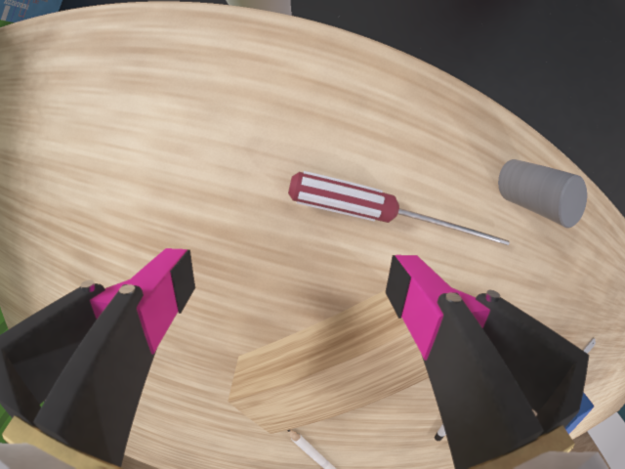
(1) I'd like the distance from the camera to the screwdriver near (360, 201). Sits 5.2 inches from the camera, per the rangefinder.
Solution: 5.2 inches.
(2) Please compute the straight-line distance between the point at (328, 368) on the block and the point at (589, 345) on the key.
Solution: 15.4 inches.
